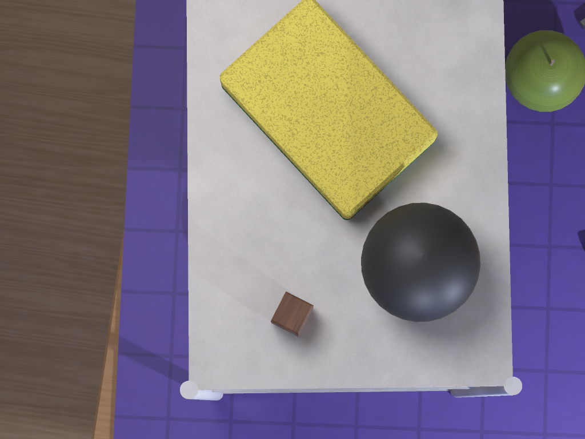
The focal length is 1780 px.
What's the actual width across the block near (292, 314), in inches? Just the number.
0.7
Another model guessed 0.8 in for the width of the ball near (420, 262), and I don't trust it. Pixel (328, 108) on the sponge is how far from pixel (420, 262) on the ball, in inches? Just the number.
4.4
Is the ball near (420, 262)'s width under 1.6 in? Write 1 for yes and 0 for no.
0
